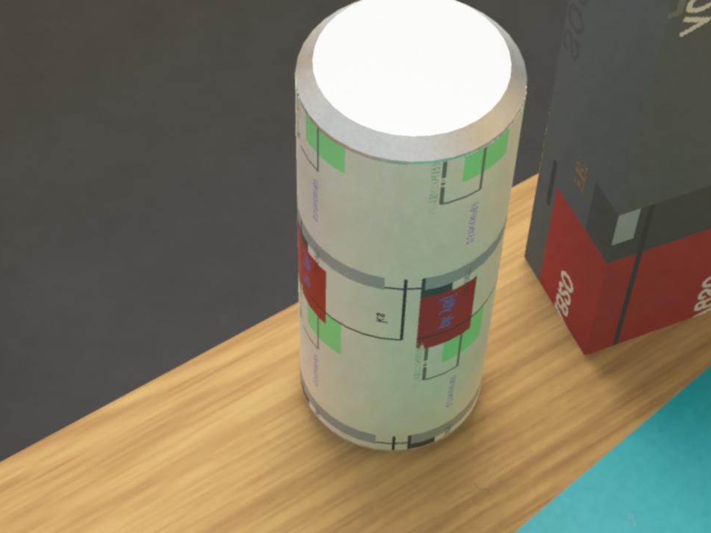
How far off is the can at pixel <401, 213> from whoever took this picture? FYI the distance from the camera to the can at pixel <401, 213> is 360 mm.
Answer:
360 mm
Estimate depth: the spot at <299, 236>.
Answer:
~401 mm
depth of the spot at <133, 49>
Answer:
~1817 mm
